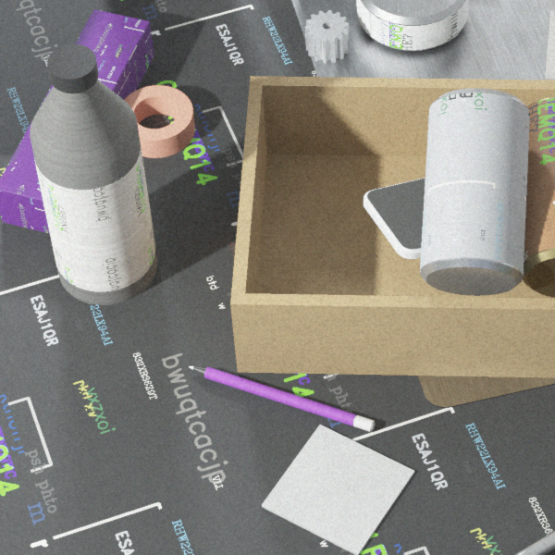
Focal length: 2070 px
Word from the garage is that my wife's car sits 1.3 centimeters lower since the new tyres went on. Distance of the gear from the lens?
154 centimeters.
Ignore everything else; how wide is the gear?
3 centimeters.
